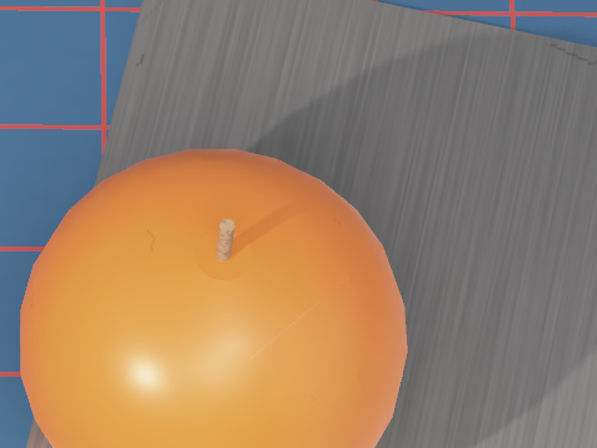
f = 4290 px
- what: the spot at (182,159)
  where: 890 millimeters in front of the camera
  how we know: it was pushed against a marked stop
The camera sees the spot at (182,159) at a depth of 890 millimeters.
